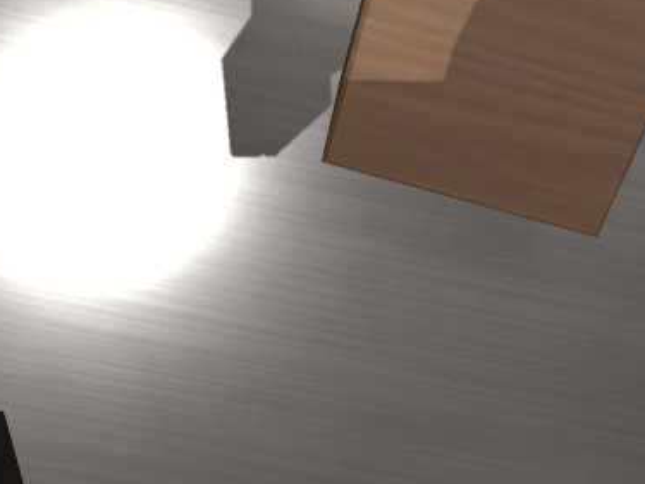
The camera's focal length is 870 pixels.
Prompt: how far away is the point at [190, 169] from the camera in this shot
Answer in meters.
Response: 0.164 metres, roughly.

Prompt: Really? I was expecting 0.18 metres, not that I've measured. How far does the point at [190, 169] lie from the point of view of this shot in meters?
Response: Approximately 0.164 metres.

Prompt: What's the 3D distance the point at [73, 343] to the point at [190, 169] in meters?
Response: Roughly 0.048 metres.

